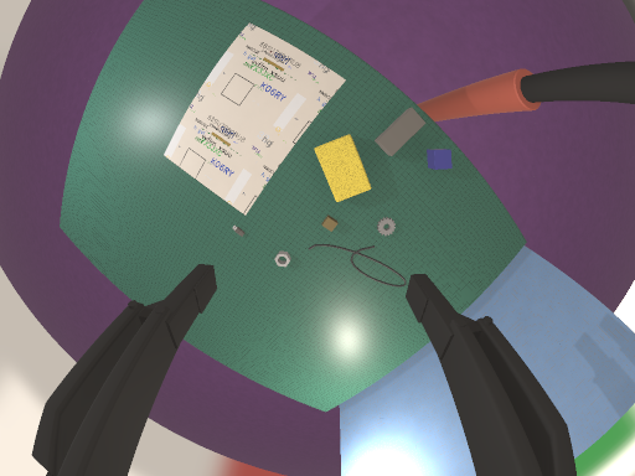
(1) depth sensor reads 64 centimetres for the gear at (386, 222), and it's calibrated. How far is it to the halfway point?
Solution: 32 centimetres
